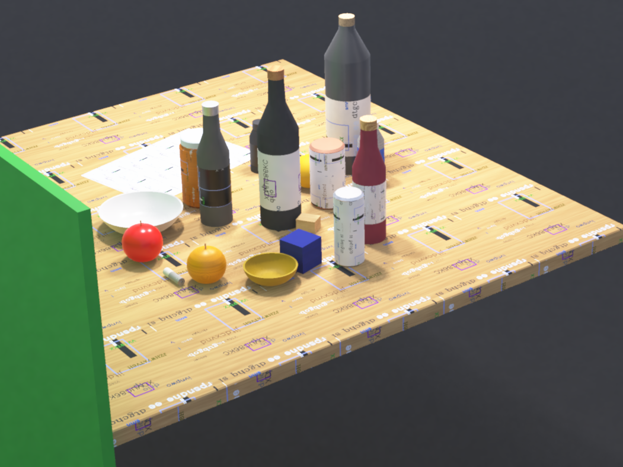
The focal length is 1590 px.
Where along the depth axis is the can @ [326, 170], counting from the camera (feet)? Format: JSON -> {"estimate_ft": 9.6}
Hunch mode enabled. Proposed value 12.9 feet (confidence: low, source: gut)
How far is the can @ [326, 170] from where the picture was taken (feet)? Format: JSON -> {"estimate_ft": 9.6}
